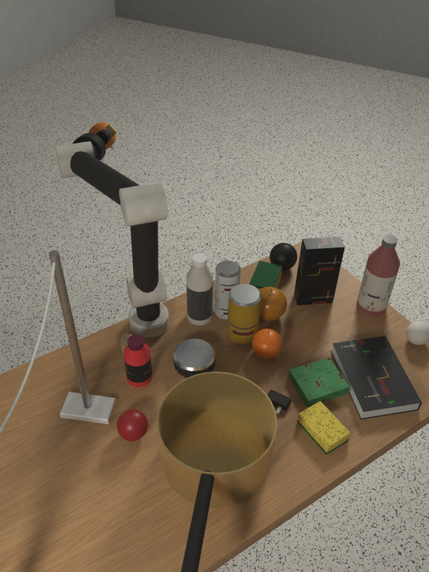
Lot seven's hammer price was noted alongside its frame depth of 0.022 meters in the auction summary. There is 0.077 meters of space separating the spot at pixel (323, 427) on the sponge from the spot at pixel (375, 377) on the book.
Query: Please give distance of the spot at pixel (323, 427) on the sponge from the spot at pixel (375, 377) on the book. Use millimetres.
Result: 77
